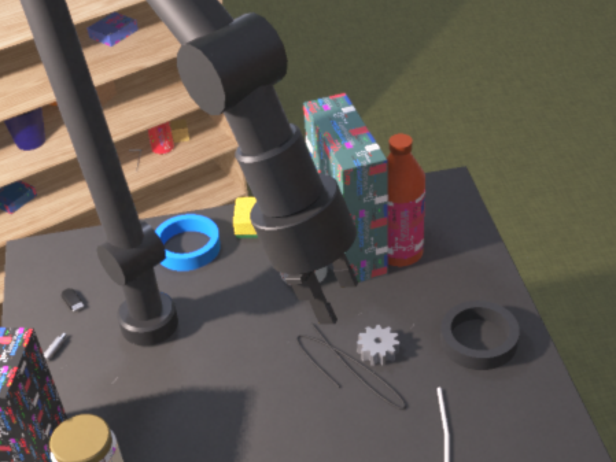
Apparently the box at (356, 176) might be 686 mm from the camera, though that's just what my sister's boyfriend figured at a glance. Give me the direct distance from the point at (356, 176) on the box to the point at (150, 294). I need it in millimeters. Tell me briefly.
Just about 304 mm.
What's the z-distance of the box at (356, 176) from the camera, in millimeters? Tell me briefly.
Depth: 1243 mm.
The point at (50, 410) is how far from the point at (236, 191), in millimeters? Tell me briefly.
It comes to 1355 mm.
